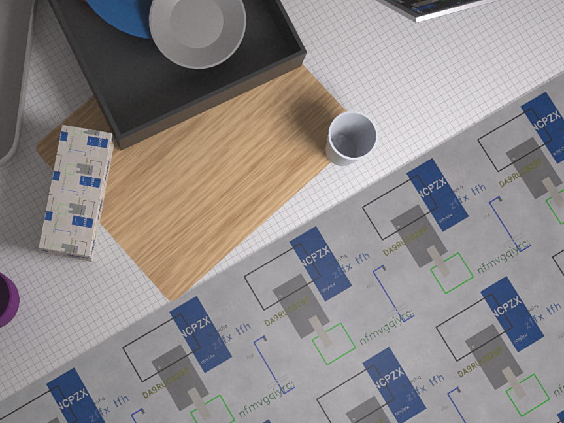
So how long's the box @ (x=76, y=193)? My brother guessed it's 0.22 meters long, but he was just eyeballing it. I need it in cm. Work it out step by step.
Distance from the camera ≈ 159.8 cm
Opposite edges: (65, 256), (88, 130)
Span in the image = √((88 − 65)² + (256 − 130)²) = 128 px
Focal length ≈ 1140 px
Real span = distance from the camera × span in the image / focal length = 159.8 × 128 / 1140 = 17.9 cm
